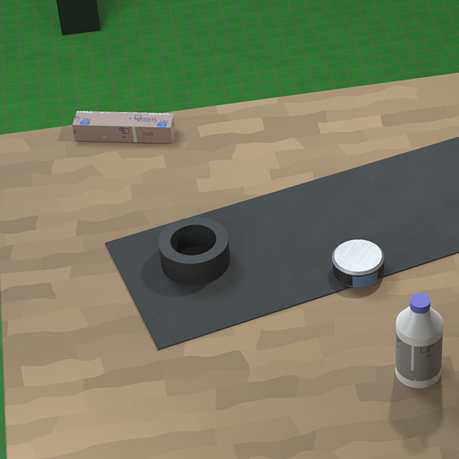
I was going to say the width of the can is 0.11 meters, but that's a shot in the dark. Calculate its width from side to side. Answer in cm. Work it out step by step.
Distance ≈ 236.6 cm
Edge pixels: (332, 263), (383, 263)
Apparent size = 383 − 332 = 51 px
Focal length ≈ 1470 px
Real size = distance × apparent size ÷ focal length = 236.6 × 51 ÷ 1470 = 8.2 cm
